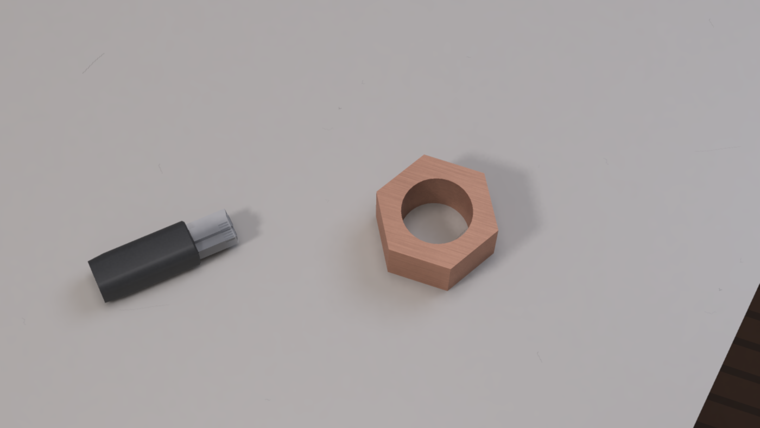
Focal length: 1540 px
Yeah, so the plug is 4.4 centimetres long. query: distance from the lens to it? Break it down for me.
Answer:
True size ≈ 4.4 cm (as stated)
Edge pixels: (96, 282), (233, 225)
Size in pixels = √((233 − 96)² + (282 − 225)²) = 148 px
Distance from the camera = focal length × true size ÷ size in pixels = 1540 × 4.4 ÷ 148 = 45.8 cm
